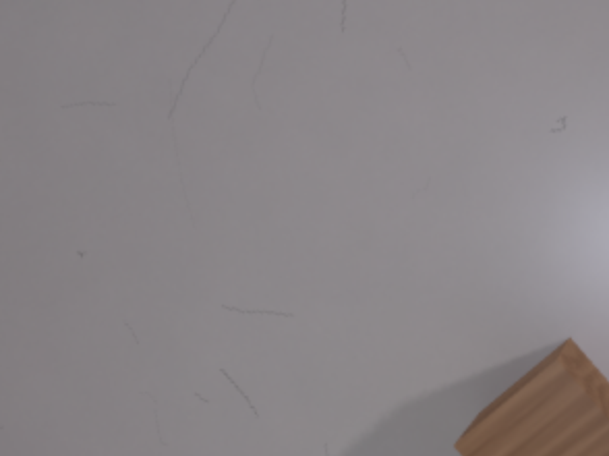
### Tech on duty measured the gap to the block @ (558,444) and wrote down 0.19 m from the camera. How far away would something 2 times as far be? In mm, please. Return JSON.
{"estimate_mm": 380}

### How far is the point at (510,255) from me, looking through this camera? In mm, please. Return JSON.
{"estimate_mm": 225}

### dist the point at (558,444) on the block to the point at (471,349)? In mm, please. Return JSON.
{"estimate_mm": 45}

